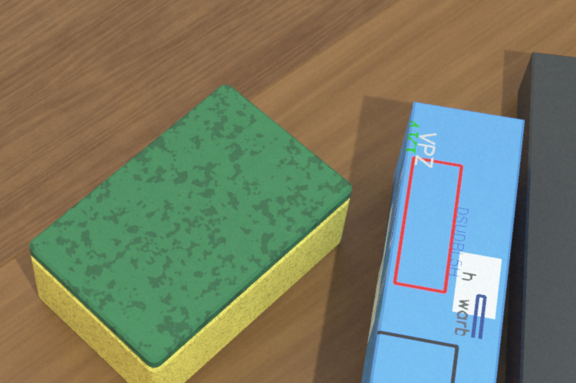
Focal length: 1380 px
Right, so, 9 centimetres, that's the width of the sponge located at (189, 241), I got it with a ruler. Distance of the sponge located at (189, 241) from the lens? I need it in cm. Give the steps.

Physical span = 9.0 cm (your figure)
Endpoints: (126, 164), (260, 313)
Span in pixels = √((260 - 126)² + (313 - 164)²) = 200 px
Depth = focal length · physical span / span in pixels = 1380 · 9.0 / 200 = 62.1 cm
